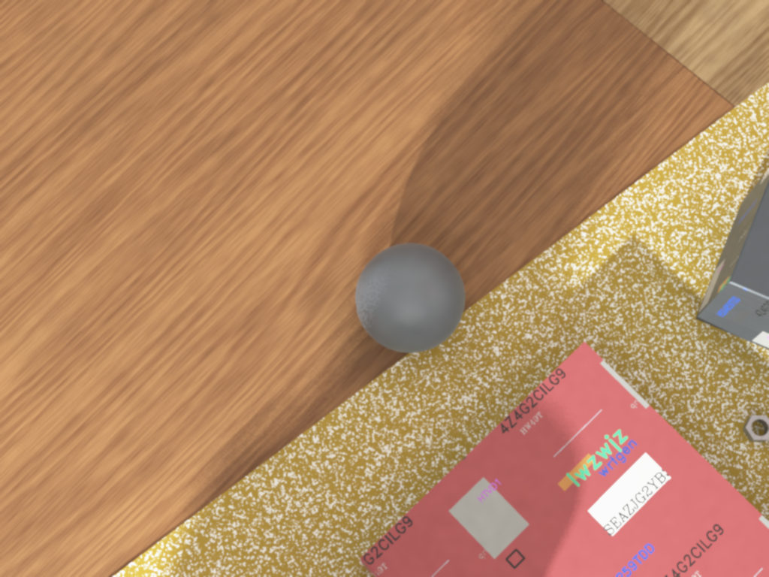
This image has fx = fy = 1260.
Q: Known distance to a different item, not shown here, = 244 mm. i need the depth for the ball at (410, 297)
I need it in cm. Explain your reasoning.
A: True size ≈ 5.5 cm
Opposite edges: (371, 337), (449, 259)
Apparent size = √((449 − 371)² + (337 − 259)²) = 110 px
Depth = focal length × true size ÷ apparent size = 1260 × 5.5 ÷ 110 = 63.0 cm
